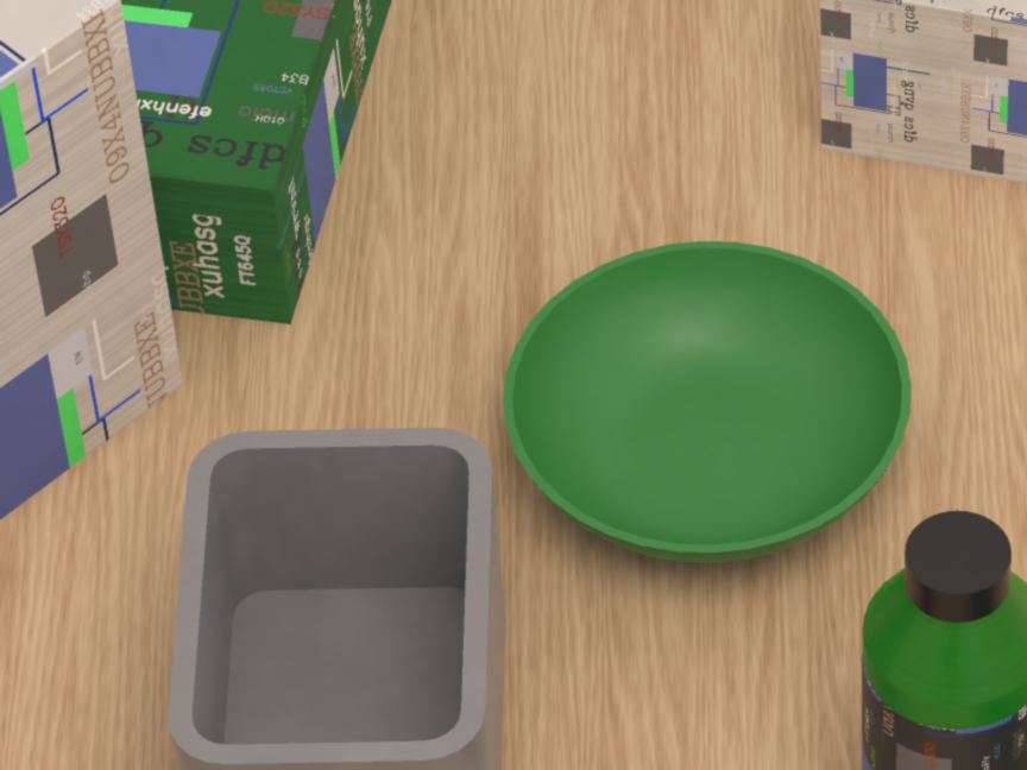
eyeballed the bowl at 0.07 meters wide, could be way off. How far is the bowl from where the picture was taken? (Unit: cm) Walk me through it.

Real span ~ 12.6 cm
Endpoints: (503, 402), (909, 402)
Span in pixels = 909 - 503 = 406 px
Focal length ~ 4960 px
Distance from the camera = focal length * real span / span in pixels = 4960 * 12.6 / 406 = 153.9 cm
